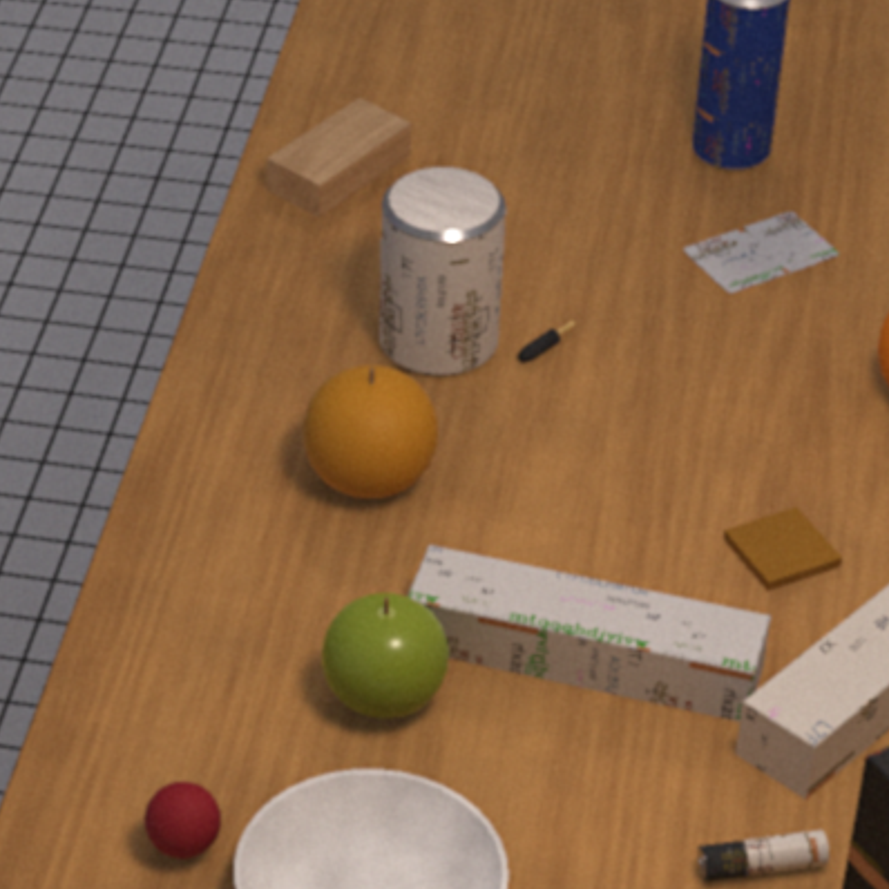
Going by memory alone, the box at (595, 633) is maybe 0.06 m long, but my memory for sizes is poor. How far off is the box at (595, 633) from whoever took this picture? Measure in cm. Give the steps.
Real span ≈ 19.4 cm
Edges: (409, 596), (761, 669)
Span in pixels = √((761 − 409)² + (669 − 596)²) = 359 px
Focal length ≈ 2990 px
Depth = focal length × real span / span in pixels = 2990 × 19.4 / 359 = 161.6 cm
